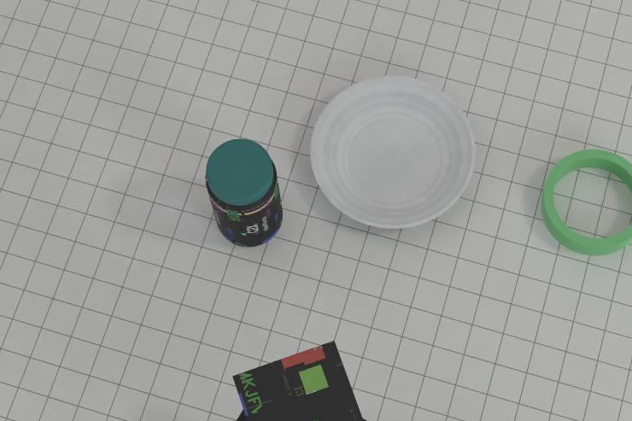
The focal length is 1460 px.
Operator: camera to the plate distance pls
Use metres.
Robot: 1.34 metres from the camera.
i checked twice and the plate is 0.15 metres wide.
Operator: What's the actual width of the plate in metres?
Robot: 0.15 metres wide.
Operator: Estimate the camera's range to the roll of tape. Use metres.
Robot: The depth is 1.34 metres.
